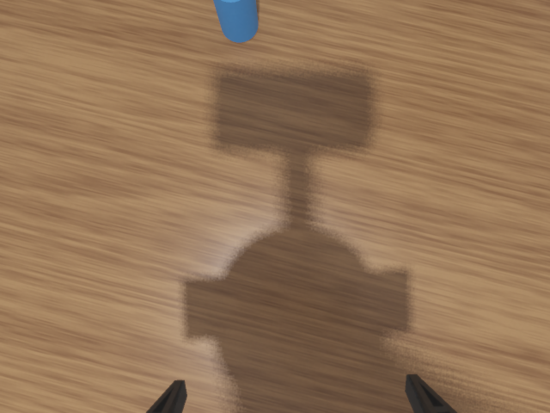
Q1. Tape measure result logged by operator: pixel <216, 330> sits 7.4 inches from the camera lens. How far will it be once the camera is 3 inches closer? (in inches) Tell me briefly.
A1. That would be 4.4 inches.

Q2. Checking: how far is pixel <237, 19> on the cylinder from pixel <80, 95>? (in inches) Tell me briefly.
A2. It comes to 4.1 inches.

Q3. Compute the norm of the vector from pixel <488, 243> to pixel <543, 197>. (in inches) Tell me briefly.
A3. Straight line: 1.6 inches.

